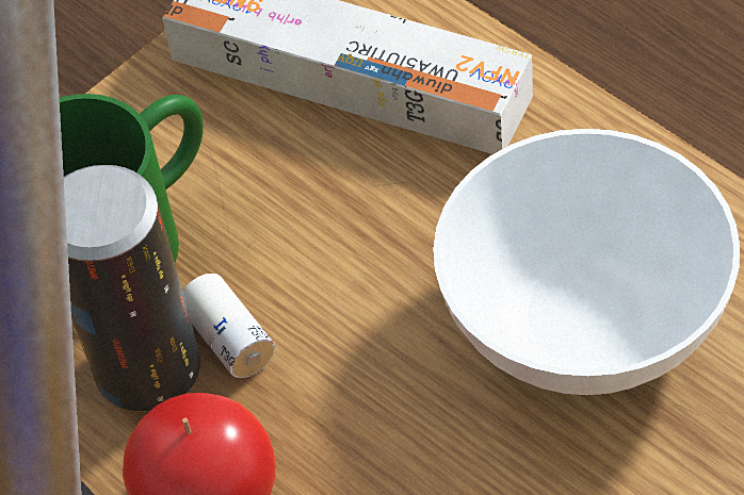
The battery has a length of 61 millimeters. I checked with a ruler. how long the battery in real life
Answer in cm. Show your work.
True span = 6.1 cm, as given
No estimate is needed, so the answer is 6.1 cm.
